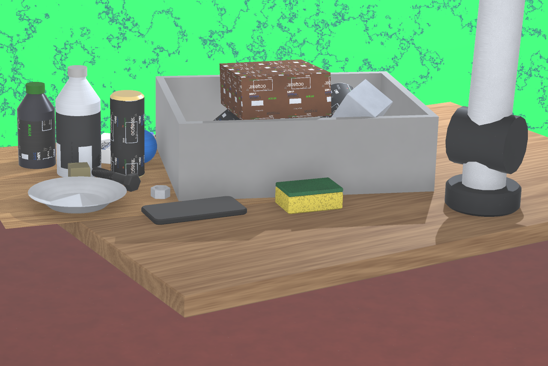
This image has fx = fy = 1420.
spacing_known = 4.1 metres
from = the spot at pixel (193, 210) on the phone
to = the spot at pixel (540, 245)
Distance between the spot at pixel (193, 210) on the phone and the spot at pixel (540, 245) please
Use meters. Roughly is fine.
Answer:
The stated value is 4.1 metres.
